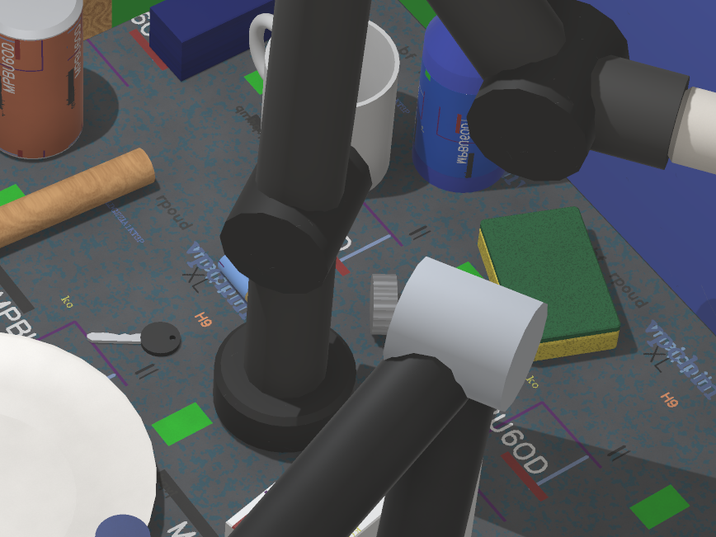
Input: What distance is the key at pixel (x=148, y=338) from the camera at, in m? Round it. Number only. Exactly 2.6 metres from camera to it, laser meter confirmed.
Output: 2.6
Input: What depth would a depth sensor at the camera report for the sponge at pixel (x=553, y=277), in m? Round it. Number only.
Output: 2.6
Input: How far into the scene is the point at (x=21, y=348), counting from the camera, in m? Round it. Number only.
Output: 2.6
